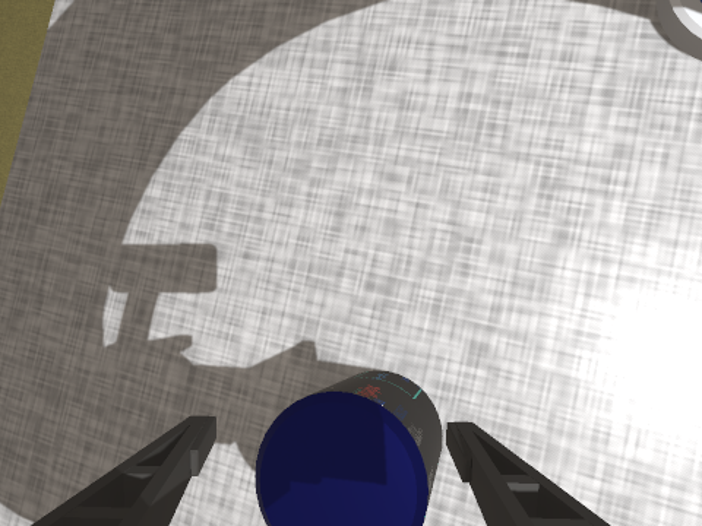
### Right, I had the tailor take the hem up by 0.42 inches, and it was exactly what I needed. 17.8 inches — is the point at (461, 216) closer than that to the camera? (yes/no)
Yes.

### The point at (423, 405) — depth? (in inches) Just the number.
10.8

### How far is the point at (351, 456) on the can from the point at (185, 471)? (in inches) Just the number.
4.3

